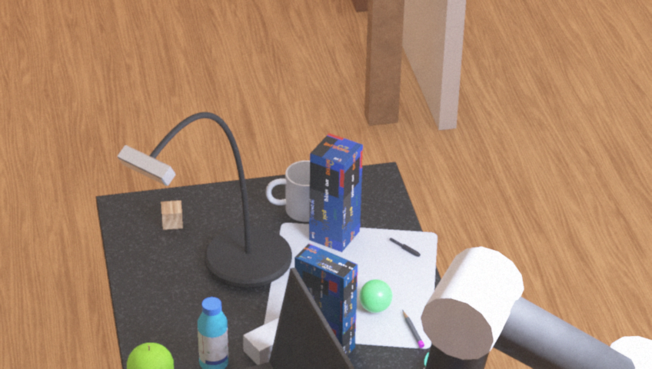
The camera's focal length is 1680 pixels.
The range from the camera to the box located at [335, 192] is 2.89 meters.
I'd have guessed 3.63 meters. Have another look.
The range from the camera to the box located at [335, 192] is 2.89 meters.
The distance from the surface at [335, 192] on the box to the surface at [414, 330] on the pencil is 0.28 meters.
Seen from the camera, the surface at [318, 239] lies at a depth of 2.98 meters.
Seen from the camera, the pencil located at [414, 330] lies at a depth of 2.8 meters.
